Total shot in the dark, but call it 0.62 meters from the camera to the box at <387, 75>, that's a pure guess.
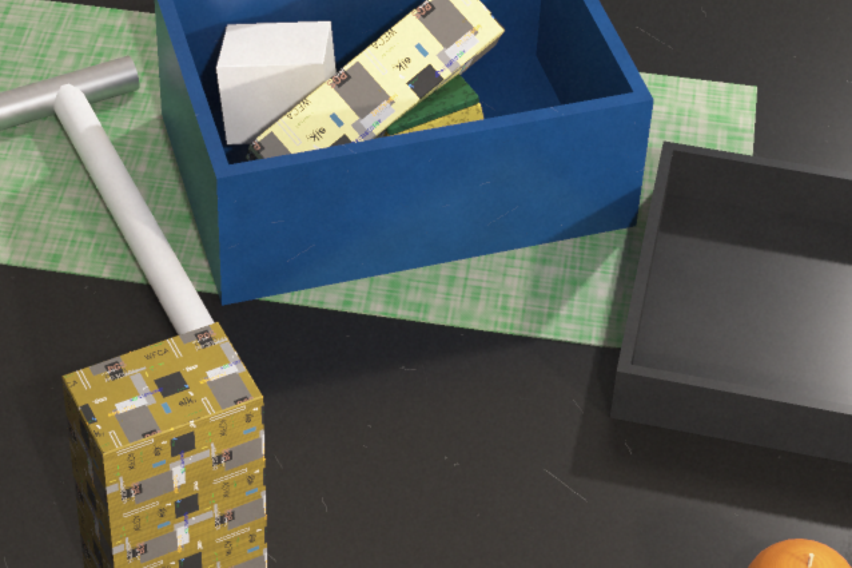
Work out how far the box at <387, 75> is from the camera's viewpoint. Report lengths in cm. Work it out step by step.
Physical span ≈ 5.1 cm
Endpoints: (349, 62), (397, 120)
Apparent span = √((397 - 349)² + (120 - 62)²) = 75 px
Focal length ≈ 2250 px
Distance = focal length × physical span / apparent span = 2250 × 5.1 / 75 = 153.0 cm
